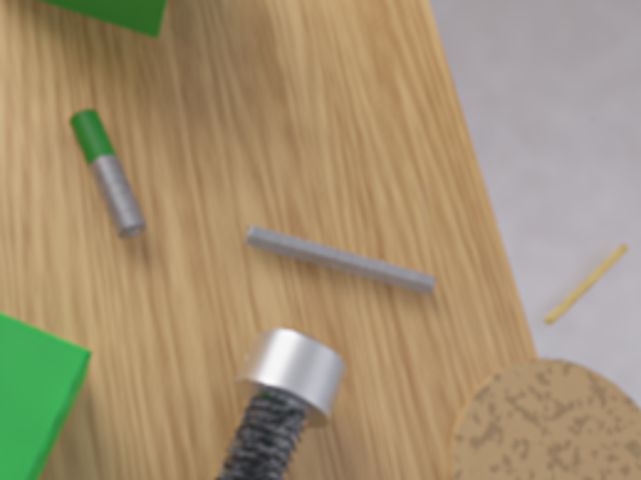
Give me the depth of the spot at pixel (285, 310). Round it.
23 cm.
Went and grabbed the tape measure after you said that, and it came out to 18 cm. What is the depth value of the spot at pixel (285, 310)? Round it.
18 cm.
